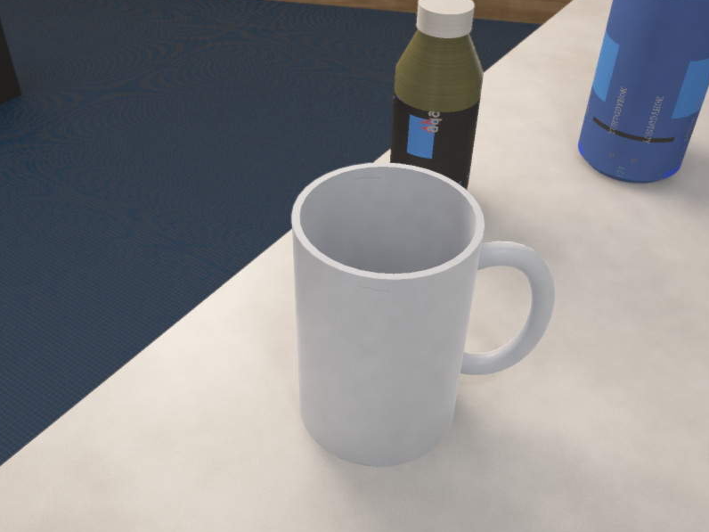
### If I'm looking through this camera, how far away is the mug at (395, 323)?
0.281 meters

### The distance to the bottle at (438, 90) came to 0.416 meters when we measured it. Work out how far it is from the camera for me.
0.416 meters

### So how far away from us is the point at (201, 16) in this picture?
2.882 meters

